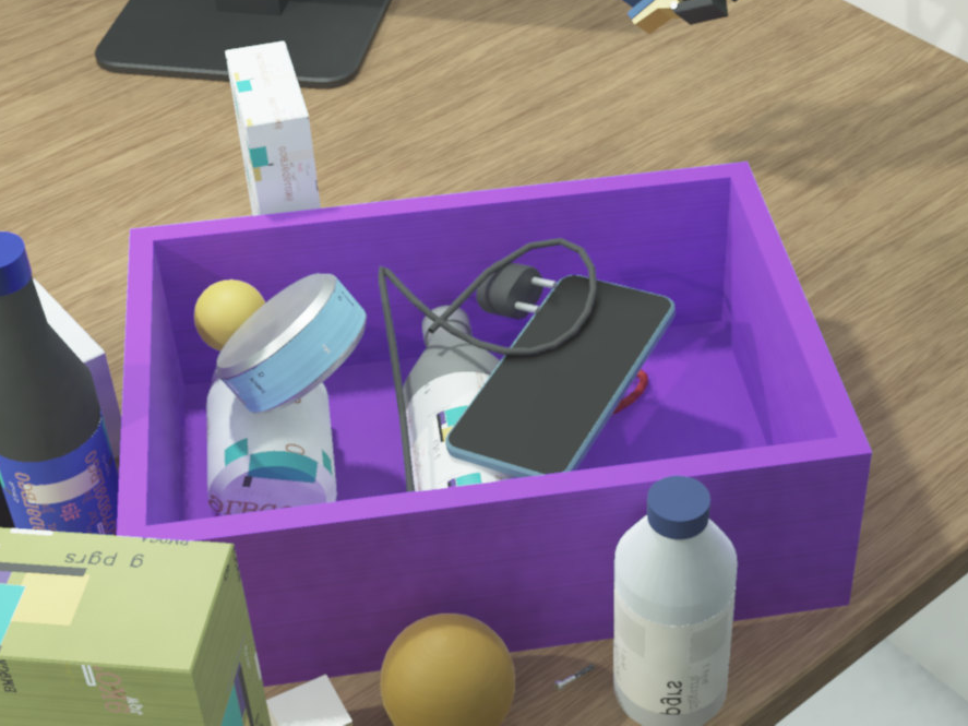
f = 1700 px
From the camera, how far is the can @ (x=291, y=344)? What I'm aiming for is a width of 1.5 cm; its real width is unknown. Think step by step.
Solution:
Physical span ≈ 8.2 cm
Edge pixels: (235, 394), (349, 294)
Span in pixels = sqrt((349 - 235)^2 + (394 - 294)^2) = 152 px
Distance from the camera = focal length * physical span / span in pixels = 1700 * 8.2 / 152 = 91.7 cm
